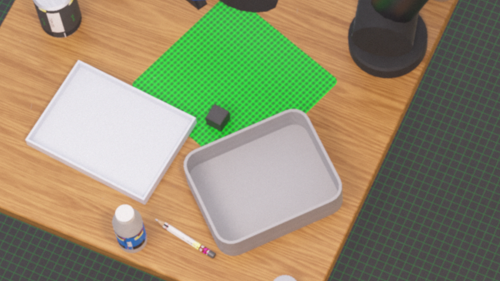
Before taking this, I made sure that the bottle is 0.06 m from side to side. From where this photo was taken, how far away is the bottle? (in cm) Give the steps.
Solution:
Real size ~ 6.0 cm (from the question)
Endpoints: (115, 233), (143, 224)
Size in the image = sqrt((143 - 115)**2 + (233 - 224)**2) = 29 px
Focal length ~ 2130 px
Depth = focal length * real size / size in the image = 2130 * 6.0 / 29 = 440.7 cm
